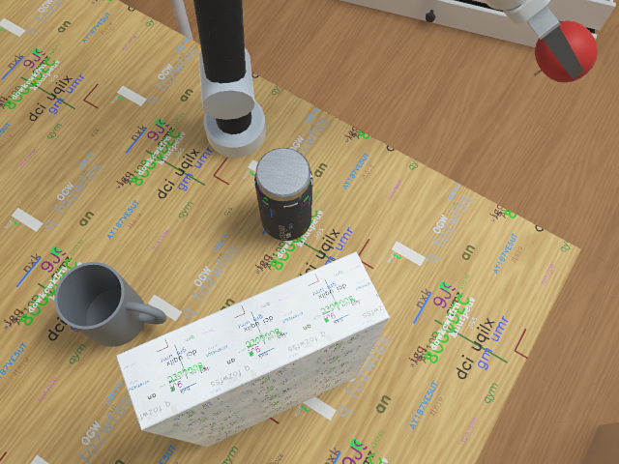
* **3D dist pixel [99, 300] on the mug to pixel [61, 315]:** 103 millimeters
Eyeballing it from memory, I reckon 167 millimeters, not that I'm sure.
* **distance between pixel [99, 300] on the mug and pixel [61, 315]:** 103 millimeters
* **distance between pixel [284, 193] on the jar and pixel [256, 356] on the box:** 262 millimeters
